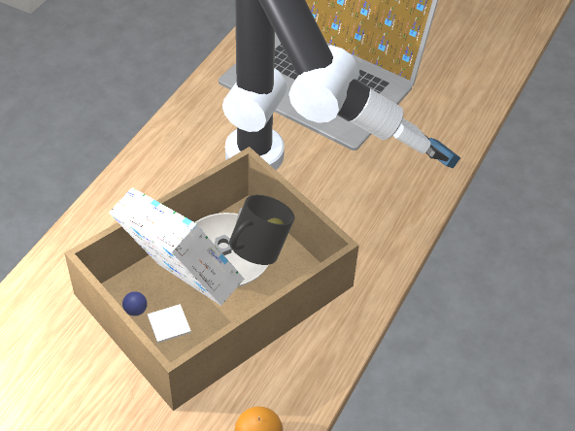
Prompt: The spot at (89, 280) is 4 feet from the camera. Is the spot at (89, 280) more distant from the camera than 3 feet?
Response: yep

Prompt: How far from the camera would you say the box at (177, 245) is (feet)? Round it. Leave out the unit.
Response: 4

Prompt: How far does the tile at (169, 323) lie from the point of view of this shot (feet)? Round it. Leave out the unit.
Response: 4

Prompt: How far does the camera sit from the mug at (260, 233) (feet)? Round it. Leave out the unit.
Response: 4

